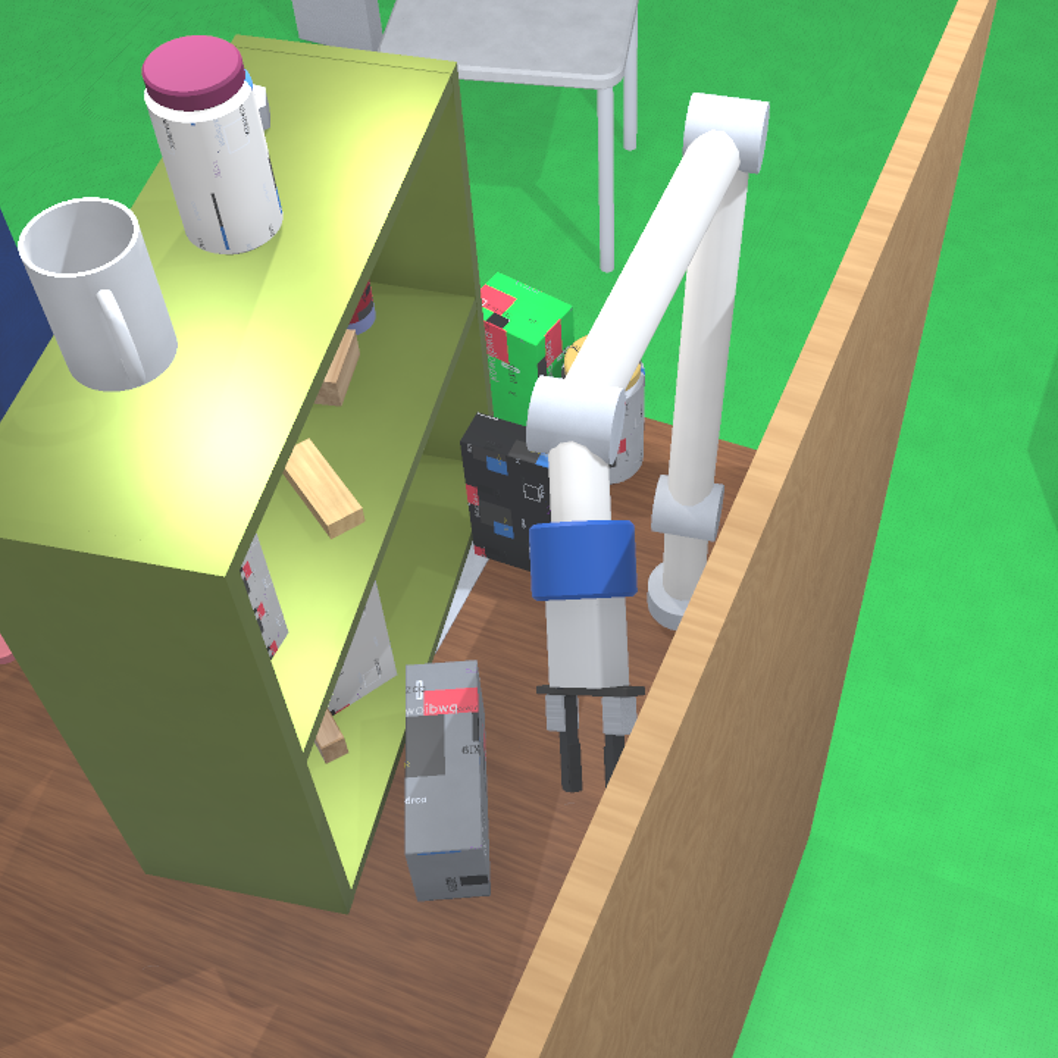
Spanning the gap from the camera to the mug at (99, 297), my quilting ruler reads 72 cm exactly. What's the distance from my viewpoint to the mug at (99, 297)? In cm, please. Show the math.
Depth: about 72.0 cm (given)
There's nothing to calculate: the depth is 72.0 cm.
